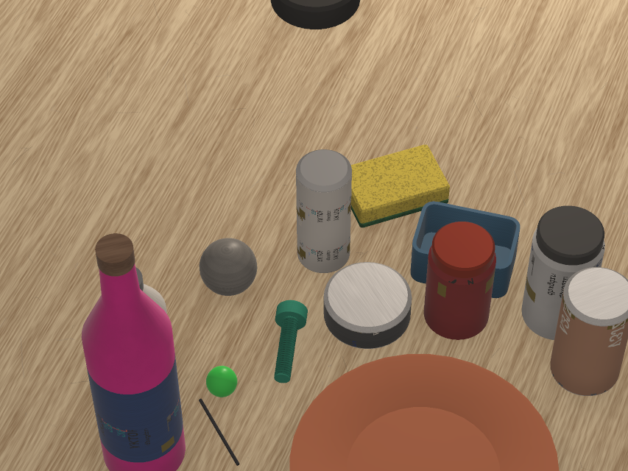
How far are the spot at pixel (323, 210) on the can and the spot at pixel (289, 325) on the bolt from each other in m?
0.12 m
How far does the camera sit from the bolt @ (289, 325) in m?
1.65 m
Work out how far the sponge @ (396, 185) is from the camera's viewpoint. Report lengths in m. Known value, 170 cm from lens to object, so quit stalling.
1.7 m
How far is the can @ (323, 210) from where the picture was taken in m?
1.59 m
